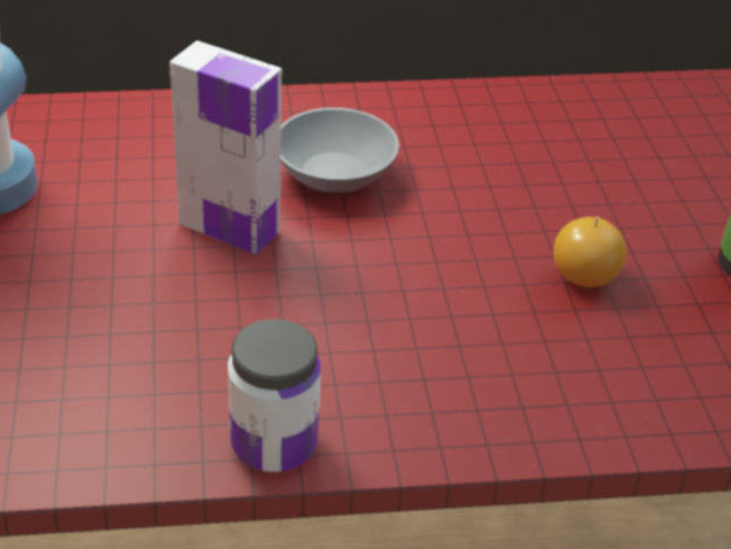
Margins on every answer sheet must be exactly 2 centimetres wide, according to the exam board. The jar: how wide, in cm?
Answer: 7 centimetres.
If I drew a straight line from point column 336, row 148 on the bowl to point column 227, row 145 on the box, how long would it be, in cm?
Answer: 21 centimetres.
